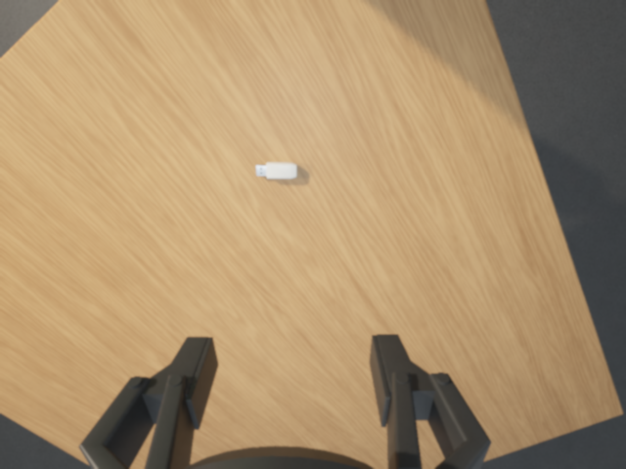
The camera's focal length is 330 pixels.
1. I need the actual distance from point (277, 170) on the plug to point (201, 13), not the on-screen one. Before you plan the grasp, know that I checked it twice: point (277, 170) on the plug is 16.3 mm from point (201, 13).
Roughly 16.3 cm. The 16.3 mm figure must have the wrong number or unit.
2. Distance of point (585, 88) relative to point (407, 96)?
around 125 cm
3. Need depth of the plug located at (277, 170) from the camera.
around 37.3 cm
